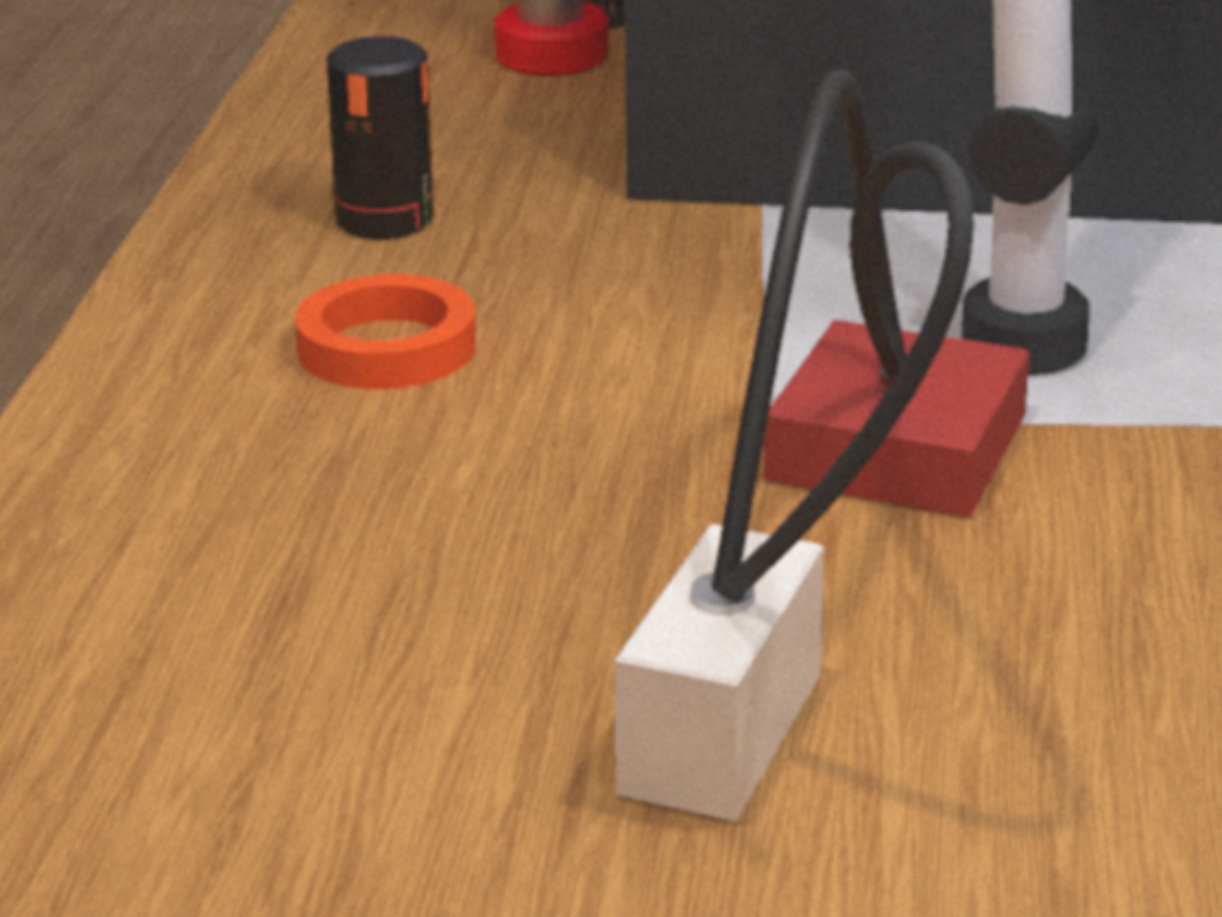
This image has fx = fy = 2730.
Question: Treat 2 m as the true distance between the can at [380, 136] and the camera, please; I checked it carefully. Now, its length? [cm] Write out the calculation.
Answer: Distance from the camera ≈ 200.0 cm (your figure)
Endpoints: (375, 35), (386, 238)
Apparent size = √((386 - 375)² + (238 - 35)²) = 203 px
True size = distance from the camera · apparent size / focal length = 200.0 · 203 / 2730 = 14.9 cm
